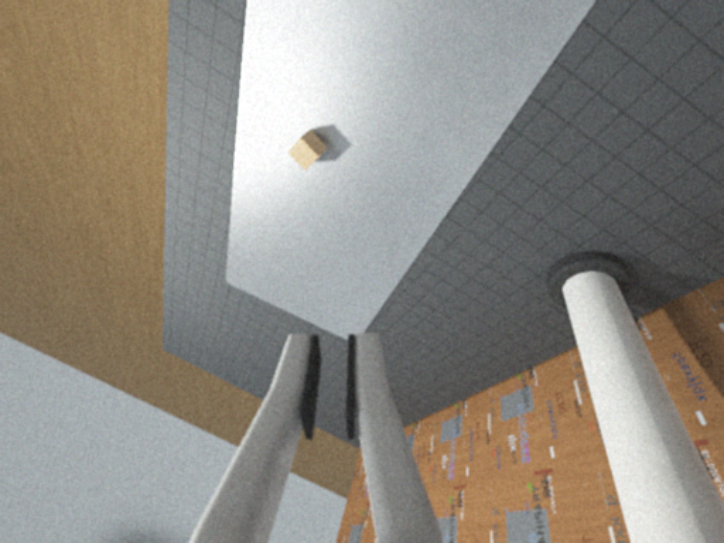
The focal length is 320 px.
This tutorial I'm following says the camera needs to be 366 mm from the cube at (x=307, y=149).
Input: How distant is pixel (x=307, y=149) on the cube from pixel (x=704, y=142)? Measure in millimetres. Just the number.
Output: 396
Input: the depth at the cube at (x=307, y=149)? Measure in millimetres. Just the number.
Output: 378
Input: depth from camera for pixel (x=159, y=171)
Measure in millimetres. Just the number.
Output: 1390
